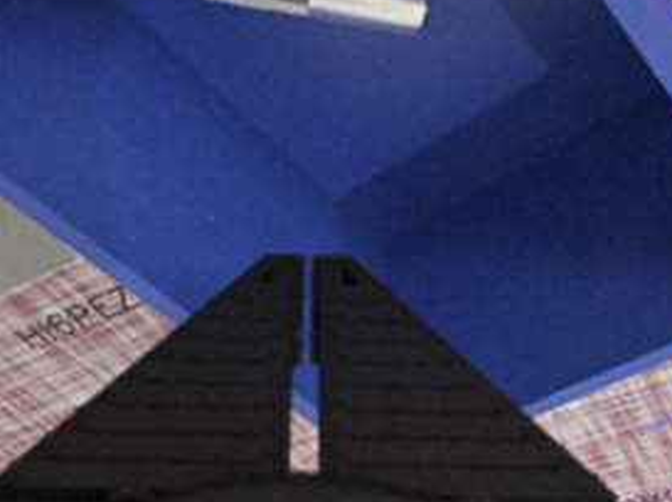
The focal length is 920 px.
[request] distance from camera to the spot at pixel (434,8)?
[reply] 0.221 m.
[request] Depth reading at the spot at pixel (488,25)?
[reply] 0.224 m.
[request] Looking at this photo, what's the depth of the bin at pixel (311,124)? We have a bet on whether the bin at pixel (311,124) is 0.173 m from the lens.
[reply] 0.246 m.
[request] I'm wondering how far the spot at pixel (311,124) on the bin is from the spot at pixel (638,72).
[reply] 0.085 m.
